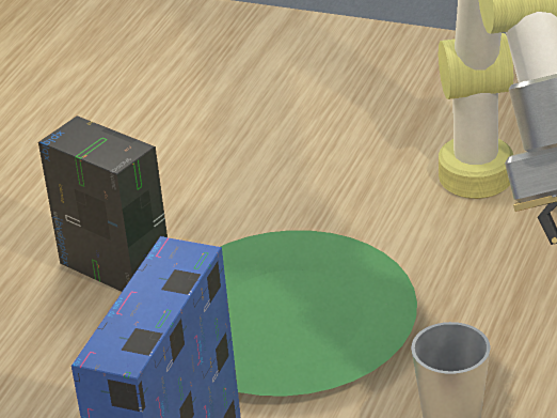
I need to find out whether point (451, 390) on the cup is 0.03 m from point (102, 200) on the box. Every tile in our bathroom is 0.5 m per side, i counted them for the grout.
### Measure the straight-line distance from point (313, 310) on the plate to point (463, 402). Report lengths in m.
0.26 m or so.

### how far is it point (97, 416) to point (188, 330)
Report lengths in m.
Estimated: 0.11 m.

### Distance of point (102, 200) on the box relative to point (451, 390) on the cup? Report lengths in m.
About 0.42 m, straight-line.

